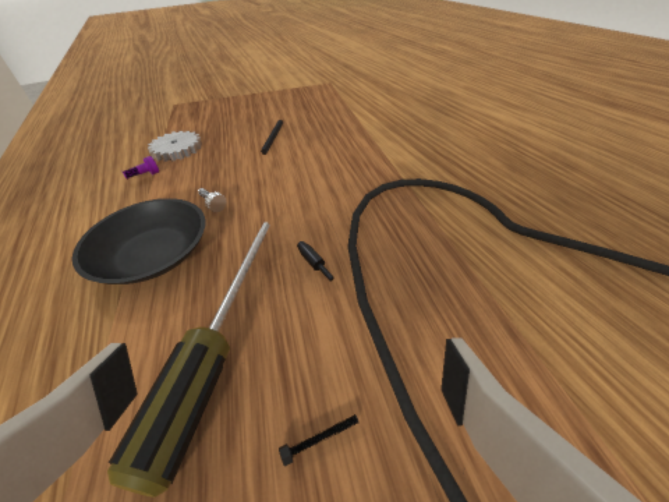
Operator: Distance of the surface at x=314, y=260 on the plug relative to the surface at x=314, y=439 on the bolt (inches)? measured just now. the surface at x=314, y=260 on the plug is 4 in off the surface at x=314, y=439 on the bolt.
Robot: 4 in
